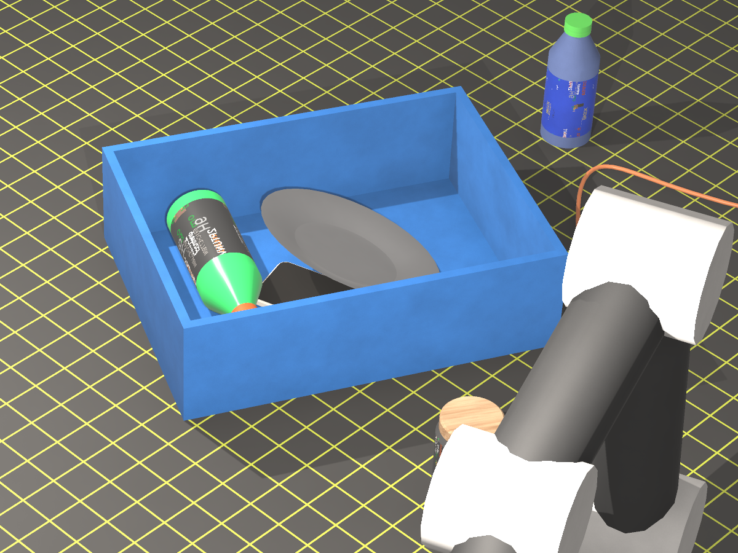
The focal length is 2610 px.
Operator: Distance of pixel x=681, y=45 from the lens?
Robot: About 3.11 m
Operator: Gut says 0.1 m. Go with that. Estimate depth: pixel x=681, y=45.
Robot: About 3.11 m
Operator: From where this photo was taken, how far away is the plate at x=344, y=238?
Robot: About 2.76 m
